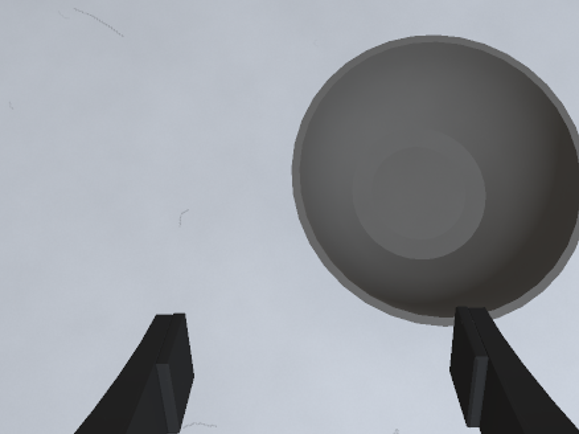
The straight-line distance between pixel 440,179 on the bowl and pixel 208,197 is 10.6 centimeters.
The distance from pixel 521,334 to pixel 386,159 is 9.5 centimeters.
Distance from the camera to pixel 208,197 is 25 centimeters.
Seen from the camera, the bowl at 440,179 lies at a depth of 24.2 centimeters.
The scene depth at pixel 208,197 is 25 centimeters.
